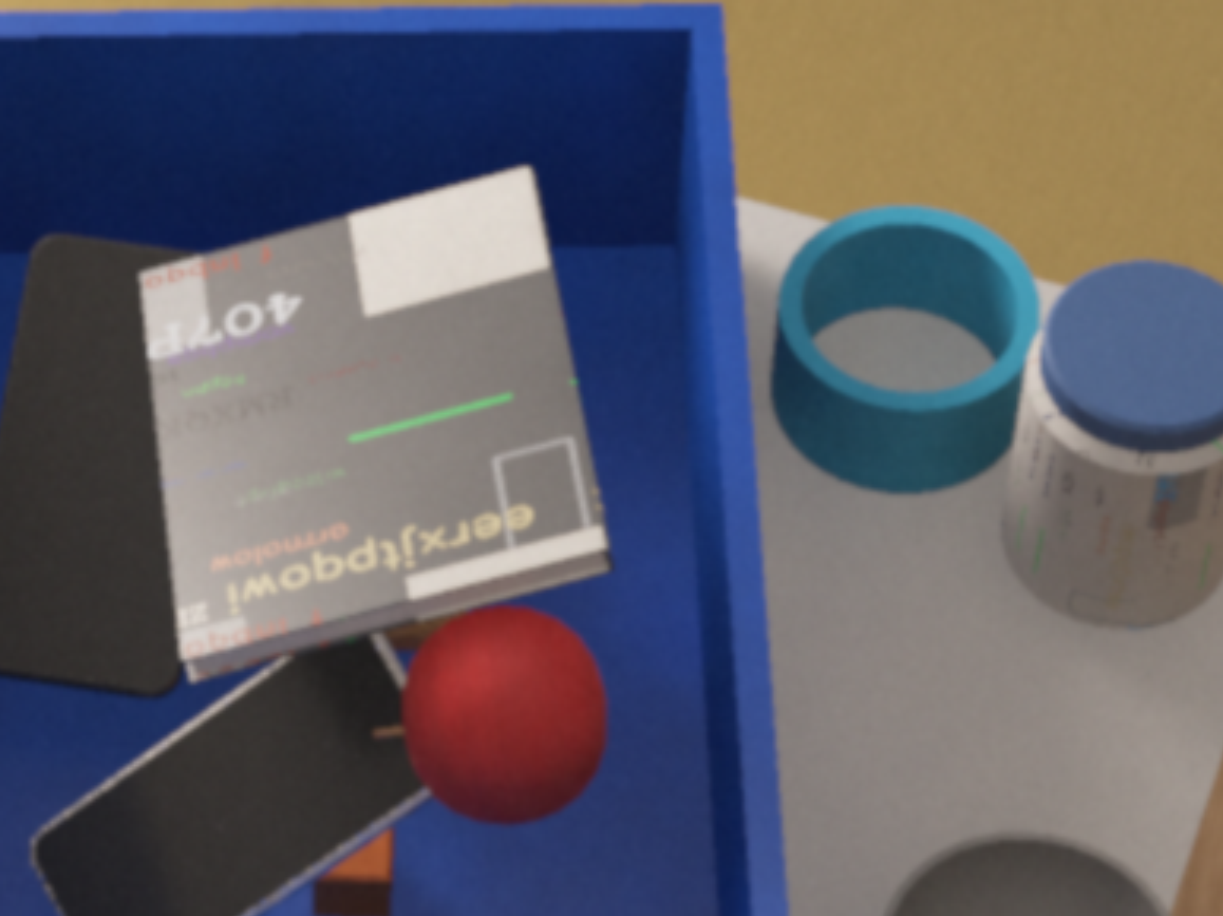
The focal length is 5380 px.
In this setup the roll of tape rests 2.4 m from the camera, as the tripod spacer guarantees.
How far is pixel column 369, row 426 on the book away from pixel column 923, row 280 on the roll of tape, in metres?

Straight line: 0.34 m.

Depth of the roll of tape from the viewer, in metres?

The depth is 2.4 m.

